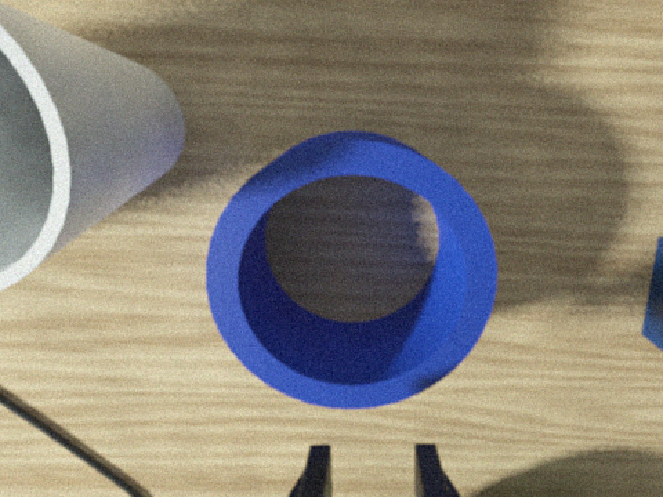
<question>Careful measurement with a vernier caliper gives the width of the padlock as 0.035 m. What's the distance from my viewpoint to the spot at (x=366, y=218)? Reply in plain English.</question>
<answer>It's 0.186 m away.</answer>
